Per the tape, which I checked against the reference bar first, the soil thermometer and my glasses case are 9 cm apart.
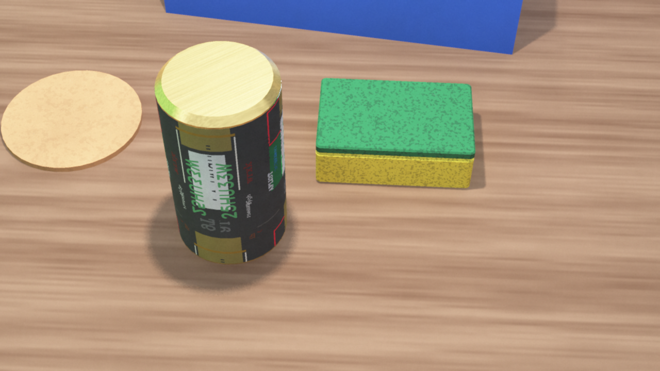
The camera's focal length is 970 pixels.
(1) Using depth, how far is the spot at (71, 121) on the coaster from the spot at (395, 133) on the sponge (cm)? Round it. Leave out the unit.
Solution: 22
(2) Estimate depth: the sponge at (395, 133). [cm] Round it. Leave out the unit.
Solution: 60
